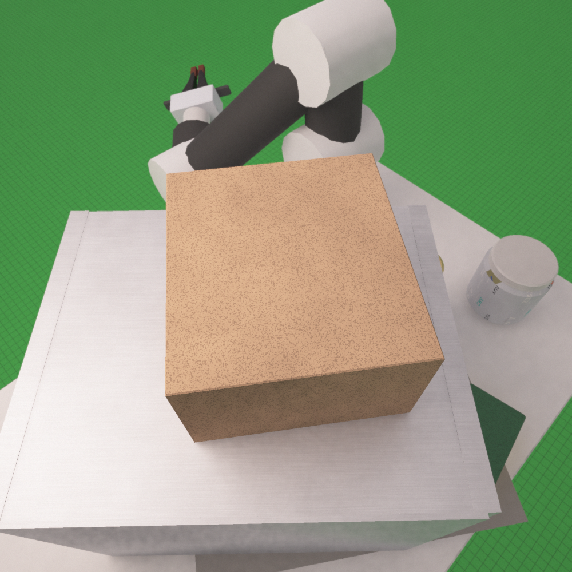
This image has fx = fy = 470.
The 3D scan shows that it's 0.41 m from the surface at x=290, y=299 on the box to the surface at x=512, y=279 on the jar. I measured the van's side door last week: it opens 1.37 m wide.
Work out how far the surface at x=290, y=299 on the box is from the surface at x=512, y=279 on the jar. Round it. 0.41 m
